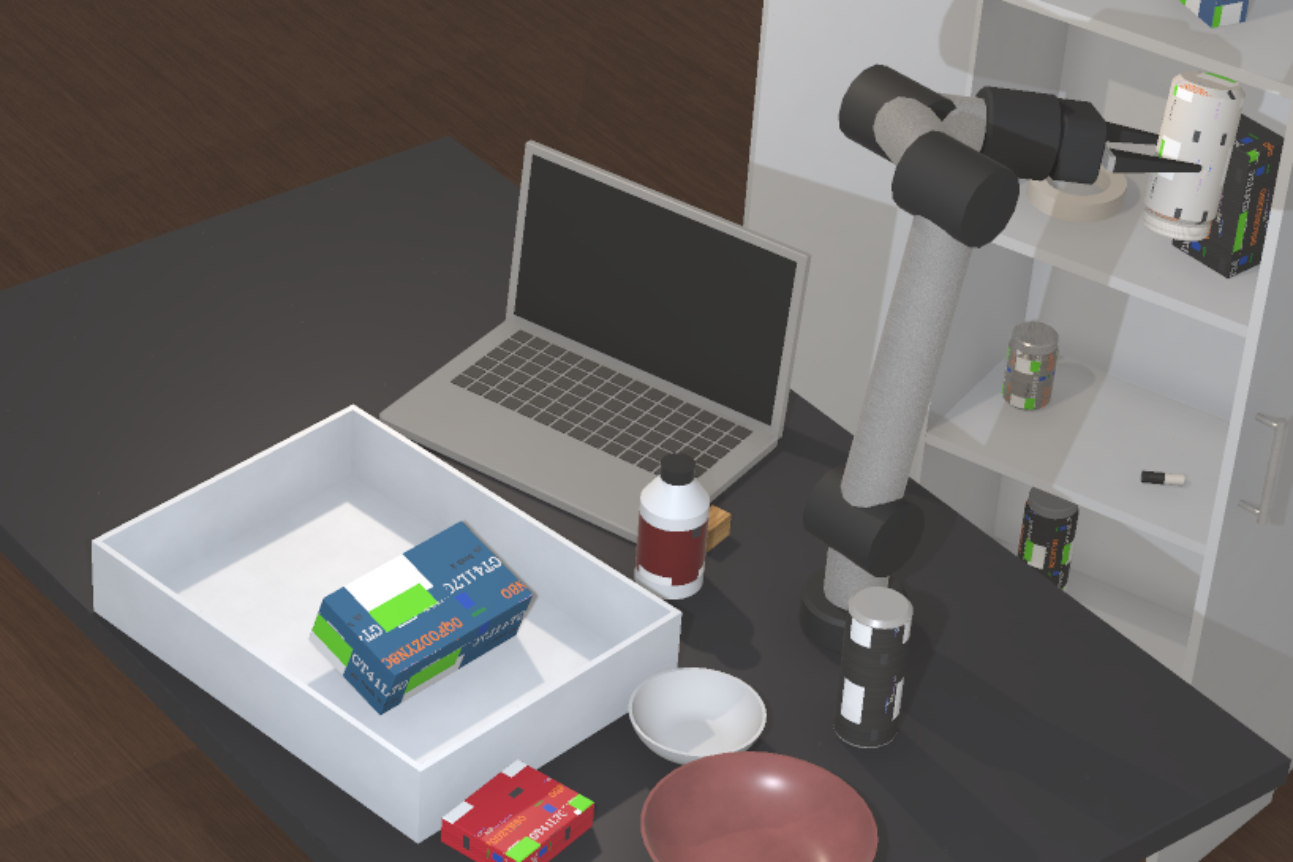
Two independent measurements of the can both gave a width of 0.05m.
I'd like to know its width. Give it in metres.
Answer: 0.05m, as you mentioned.
